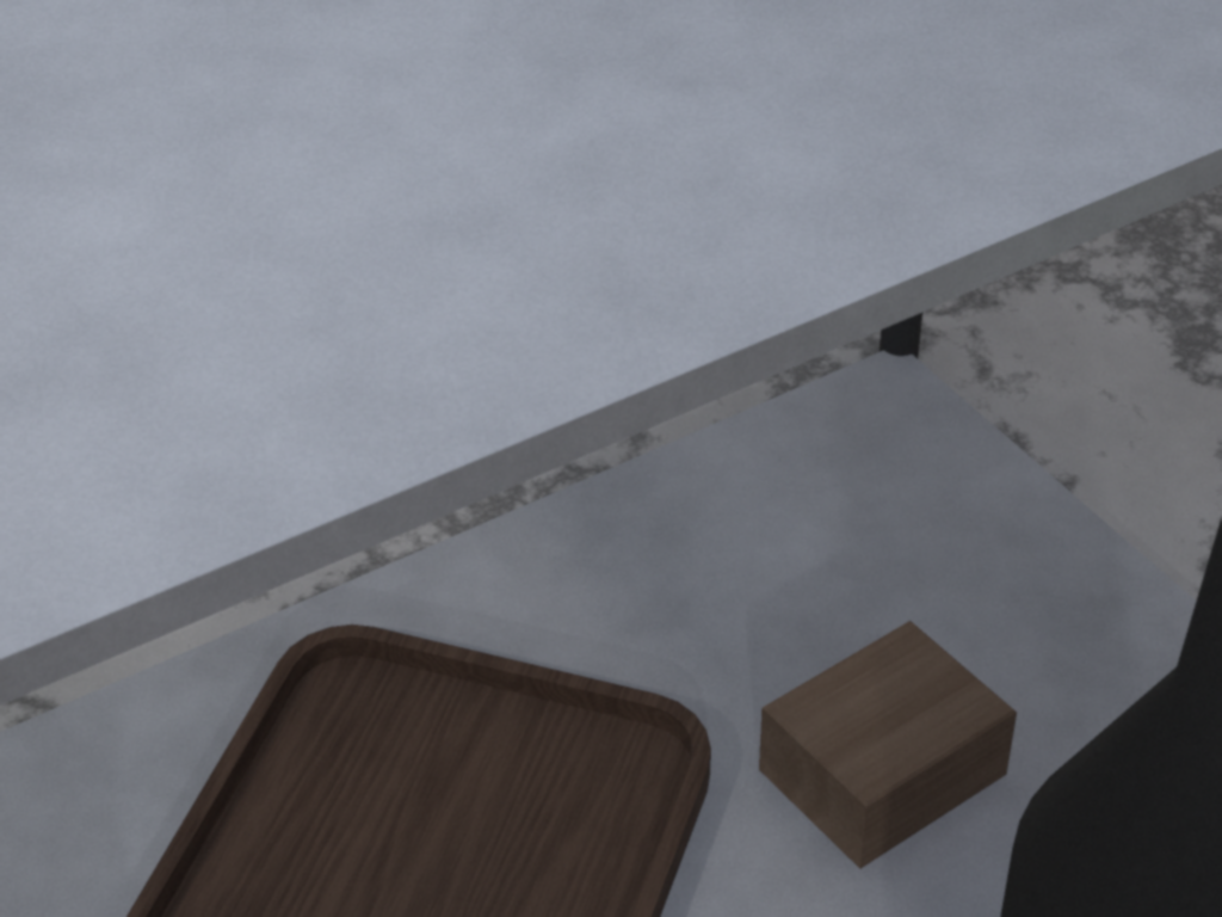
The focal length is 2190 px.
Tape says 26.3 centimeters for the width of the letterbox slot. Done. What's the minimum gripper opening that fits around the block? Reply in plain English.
Edge to edge, the block spans 6.6 centimeters.
